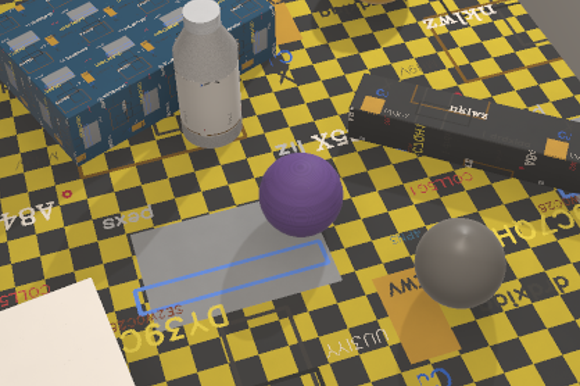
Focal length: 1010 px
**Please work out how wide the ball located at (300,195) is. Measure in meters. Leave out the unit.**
0.063

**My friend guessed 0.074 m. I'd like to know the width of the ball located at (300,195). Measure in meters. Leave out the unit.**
0.063

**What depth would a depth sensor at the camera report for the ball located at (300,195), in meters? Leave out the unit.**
0.765

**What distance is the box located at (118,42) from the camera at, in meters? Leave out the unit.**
0.888

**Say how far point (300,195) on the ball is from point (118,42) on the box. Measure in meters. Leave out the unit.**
0.234

